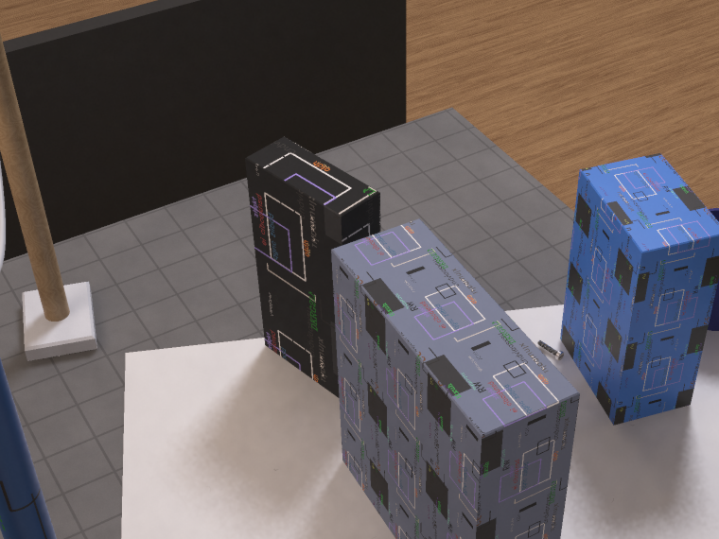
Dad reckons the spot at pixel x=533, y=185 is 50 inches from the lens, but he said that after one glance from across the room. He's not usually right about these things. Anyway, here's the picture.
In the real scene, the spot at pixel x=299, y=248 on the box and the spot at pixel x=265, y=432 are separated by 6 inches, point to point.
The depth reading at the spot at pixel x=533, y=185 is 44 inches.
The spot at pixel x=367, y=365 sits 29 inches from the camera.
